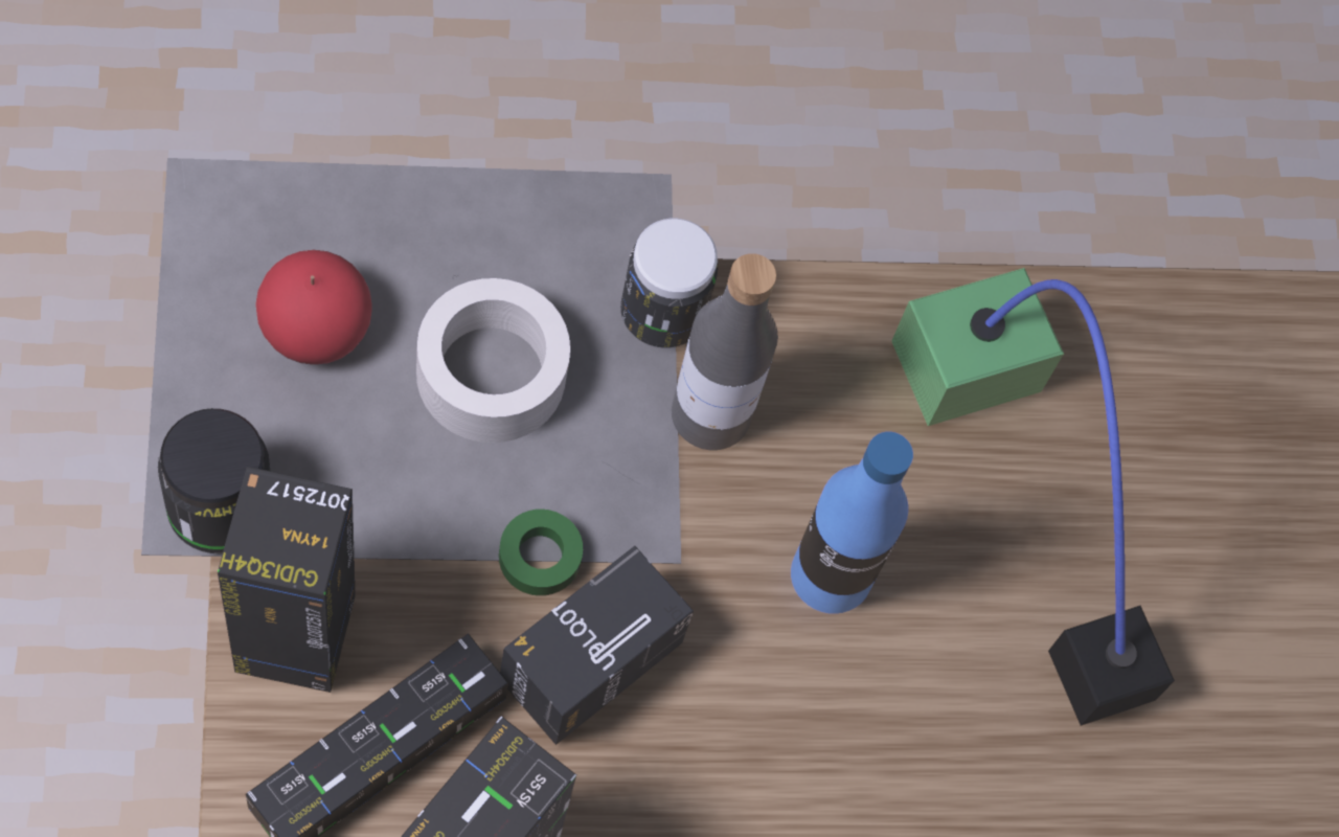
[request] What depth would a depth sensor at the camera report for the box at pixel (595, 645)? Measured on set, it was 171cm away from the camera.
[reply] I'll go with the given 171cm.
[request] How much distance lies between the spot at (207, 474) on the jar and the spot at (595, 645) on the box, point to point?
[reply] I get 29cm.
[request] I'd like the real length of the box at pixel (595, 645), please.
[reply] 13cm end to end.
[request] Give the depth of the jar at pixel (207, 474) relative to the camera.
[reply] Depth: 170cm.
